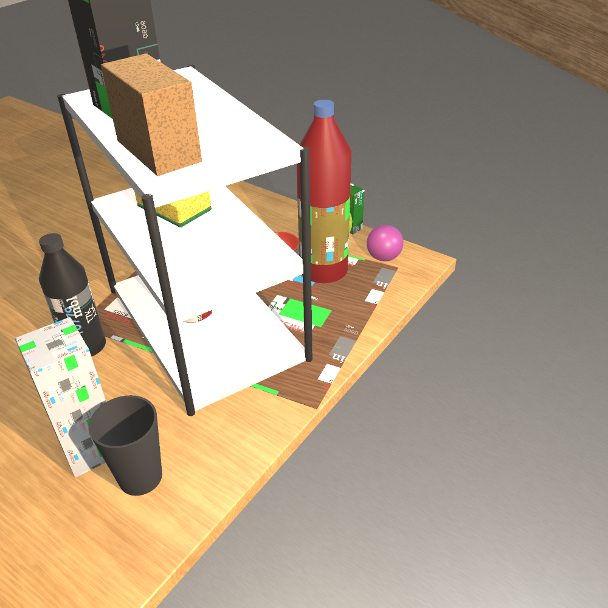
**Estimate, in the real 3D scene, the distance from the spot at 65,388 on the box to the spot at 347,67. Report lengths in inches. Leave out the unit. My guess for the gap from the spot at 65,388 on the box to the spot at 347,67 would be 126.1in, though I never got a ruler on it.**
139.3

